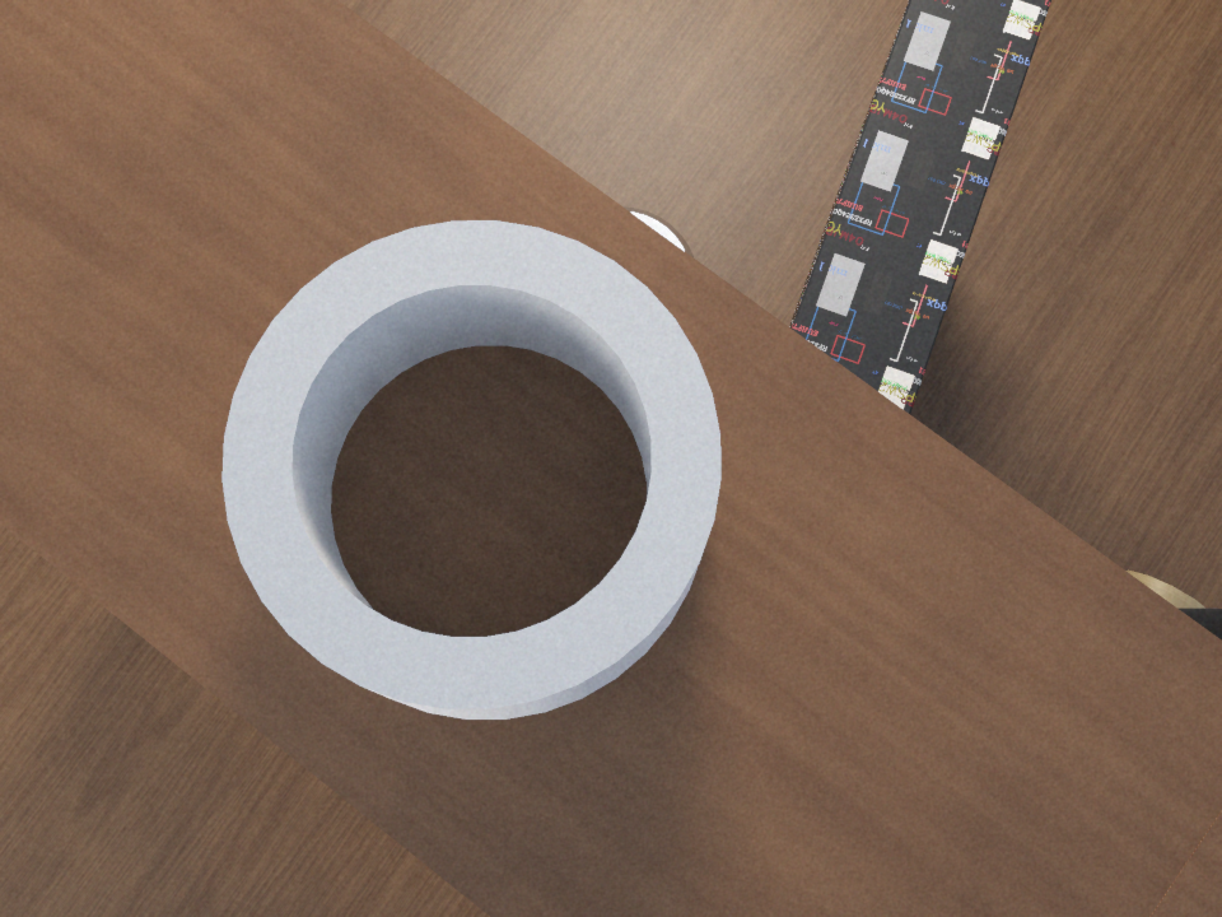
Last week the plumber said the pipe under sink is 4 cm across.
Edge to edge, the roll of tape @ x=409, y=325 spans 10.5 cm.
